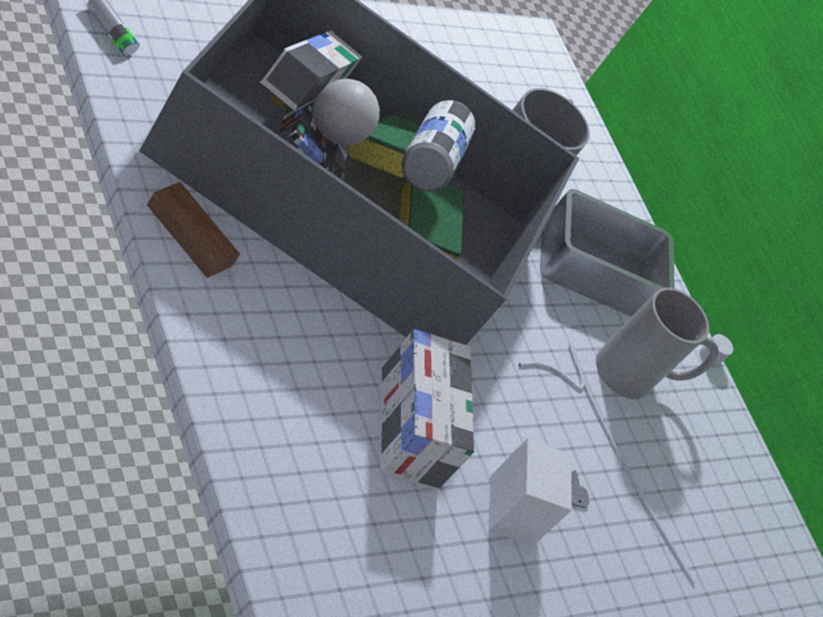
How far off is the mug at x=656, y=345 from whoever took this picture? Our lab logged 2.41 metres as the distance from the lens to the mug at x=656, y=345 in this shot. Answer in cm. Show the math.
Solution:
Distance from the camera ~ 241.0 cm, as given
No estimate is needed, so the answer is 241.0 cm.
